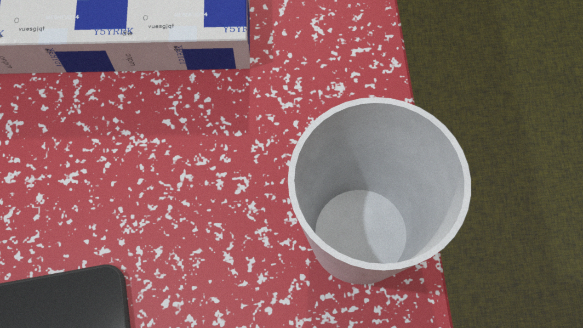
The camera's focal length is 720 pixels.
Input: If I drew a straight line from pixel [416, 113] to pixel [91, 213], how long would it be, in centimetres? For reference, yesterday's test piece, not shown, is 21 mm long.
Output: 20.9 centimetres
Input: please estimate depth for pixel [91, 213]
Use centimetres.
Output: 43.8 centimetres
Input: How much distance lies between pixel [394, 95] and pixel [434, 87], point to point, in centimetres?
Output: 106.2 centimetres
